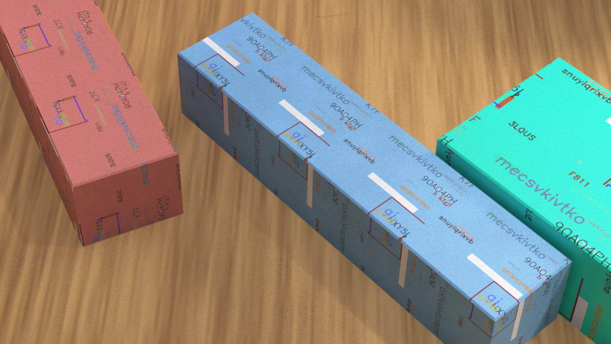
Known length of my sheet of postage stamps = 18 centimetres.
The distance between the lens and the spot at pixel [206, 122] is 59.3 centimetres.
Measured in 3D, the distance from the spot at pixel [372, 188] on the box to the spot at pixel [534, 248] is 7.1 centimetres.
